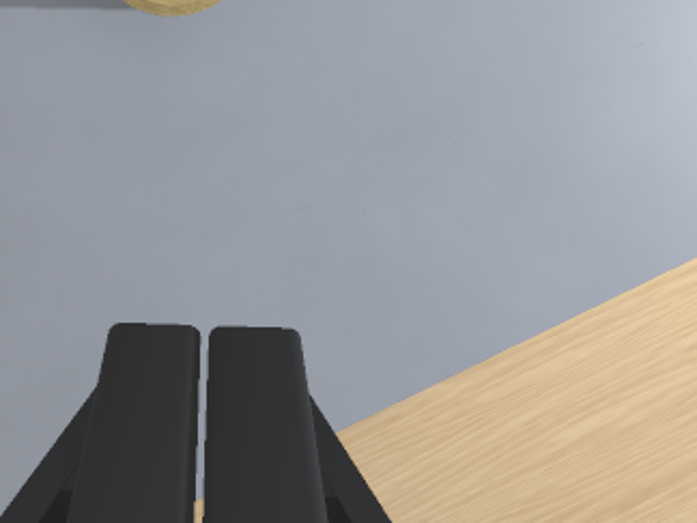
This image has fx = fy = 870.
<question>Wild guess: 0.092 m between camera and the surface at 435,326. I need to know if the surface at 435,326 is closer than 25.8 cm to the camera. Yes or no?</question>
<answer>no</answer>
